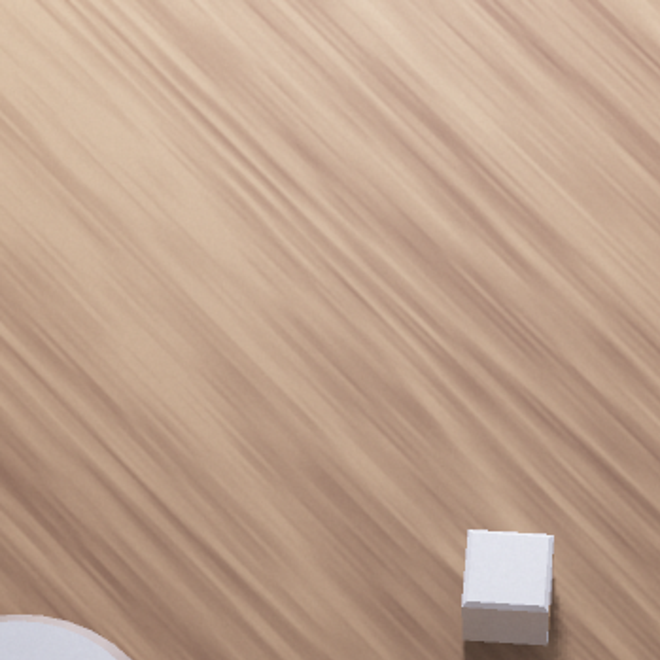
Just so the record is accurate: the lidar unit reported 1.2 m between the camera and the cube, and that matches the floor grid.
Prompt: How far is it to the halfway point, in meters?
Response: 0.6 m.

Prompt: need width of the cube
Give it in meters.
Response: 0.02 m.

